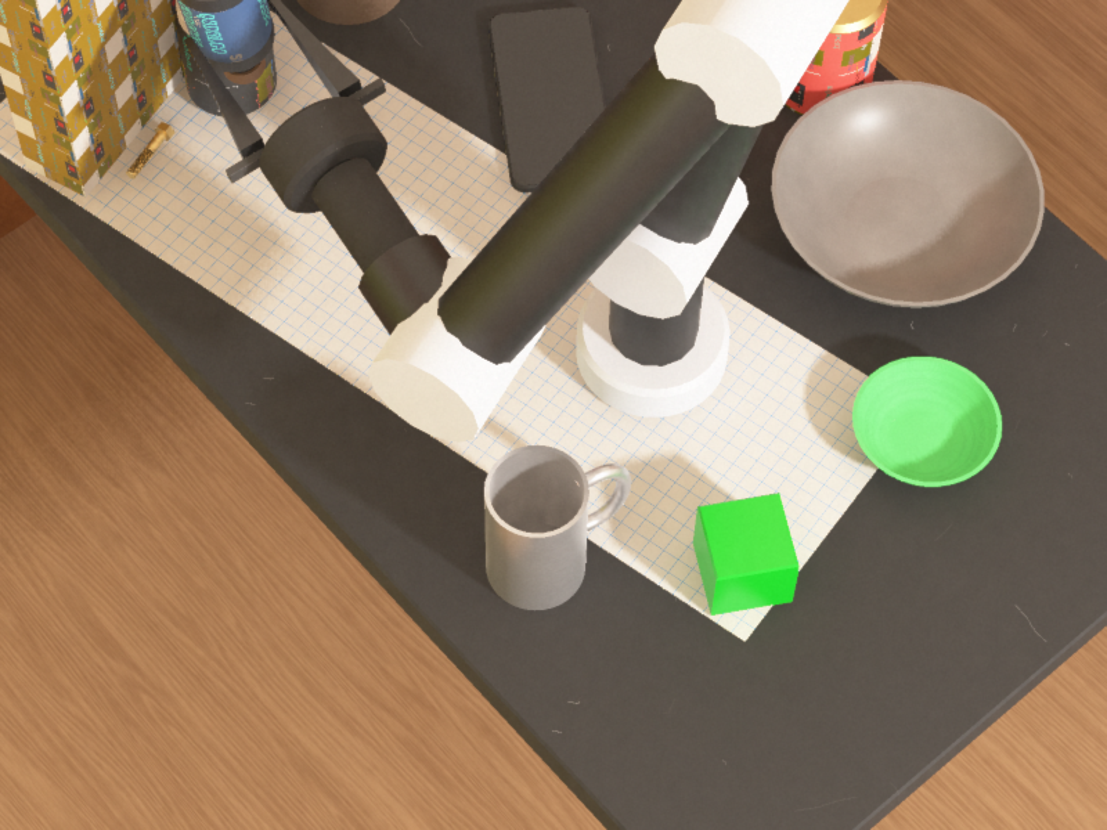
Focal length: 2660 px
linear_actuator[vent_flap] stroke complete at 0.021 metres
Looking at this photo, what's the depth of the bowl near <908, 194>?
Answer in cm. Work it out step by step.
True size ~ 19.0 cm
Edges: (772, 194), (1044, 194)
Size in the image = 1044 - 772 = 272 px
Distance = focal length * true size / size in the image = 2660 * 19.0 / 272 = 185.8 cm
